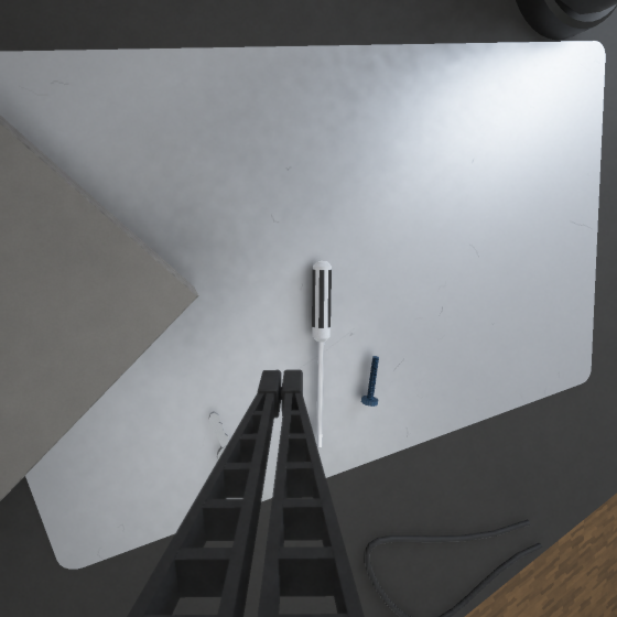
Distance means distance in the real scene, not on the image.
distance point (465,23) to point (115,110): 23 centimeters
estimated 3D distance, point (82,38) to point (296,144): 12 centimeters
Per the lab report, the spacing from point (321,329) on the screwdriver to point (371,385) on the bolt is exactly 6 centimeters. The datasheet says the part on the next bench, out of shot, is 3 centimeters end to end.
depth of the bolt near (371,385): 28 centimeters
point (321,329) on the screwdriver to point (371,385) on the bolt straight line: 6 centimeters
